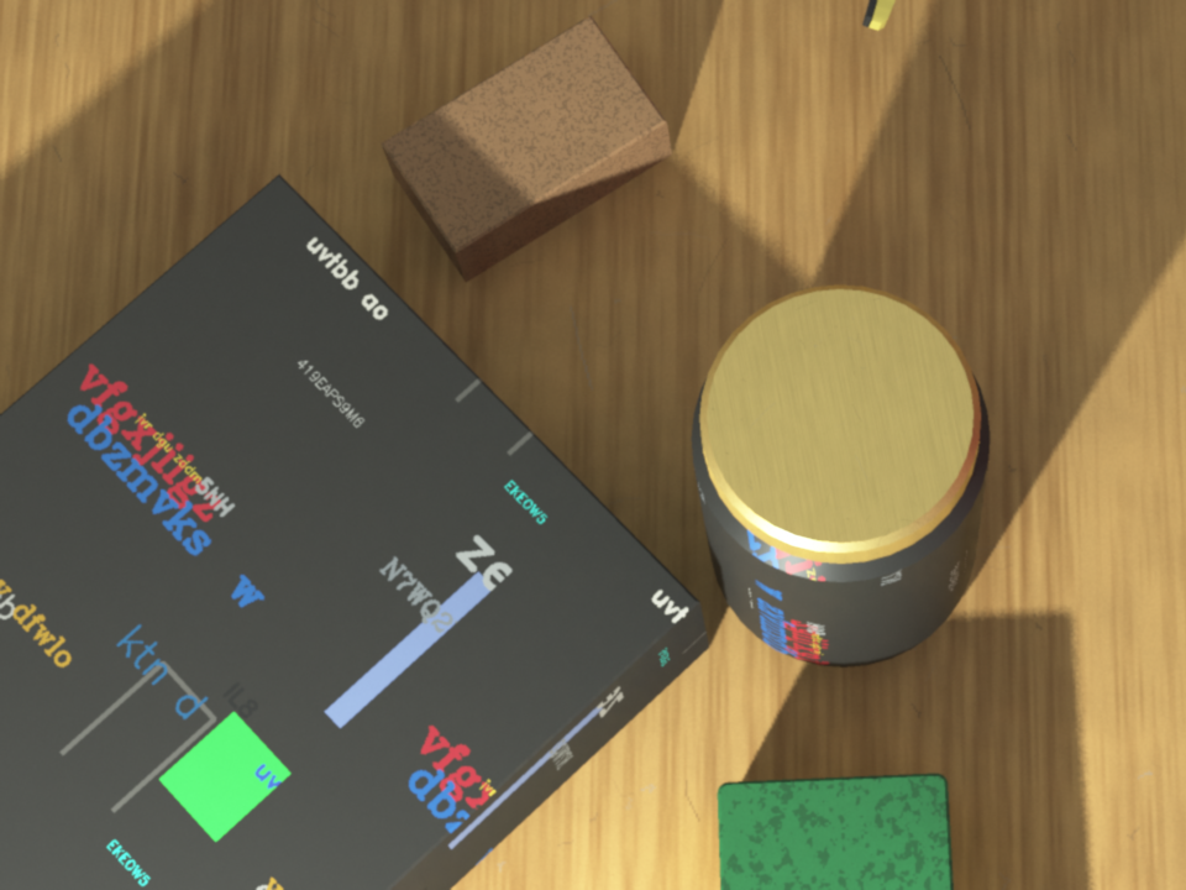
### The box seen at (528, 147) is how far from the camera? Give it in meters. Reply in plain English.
Somewhere near 0.923m.

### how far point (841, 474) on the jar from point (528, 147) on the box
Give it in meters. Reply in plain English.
Straight line: 0.192m.

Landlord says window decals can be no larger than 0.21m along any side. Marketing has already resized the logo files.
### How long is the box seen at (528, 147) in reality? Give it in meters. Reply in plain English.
Somewhere around 0.078m.

